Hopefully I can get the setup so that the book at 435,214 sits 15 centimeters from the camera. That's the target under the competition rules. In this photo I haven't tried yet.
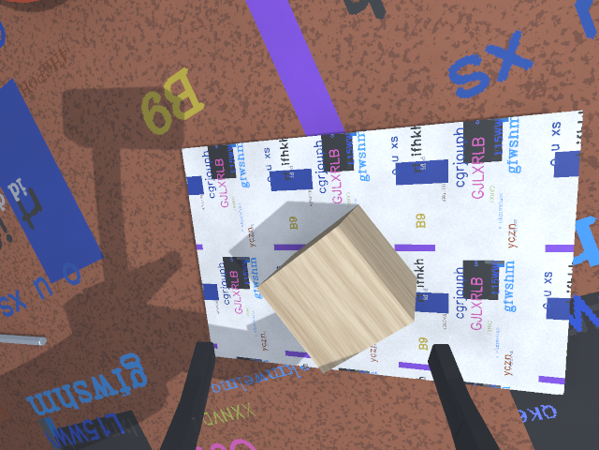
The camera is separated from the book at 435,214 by 18 centimeters.
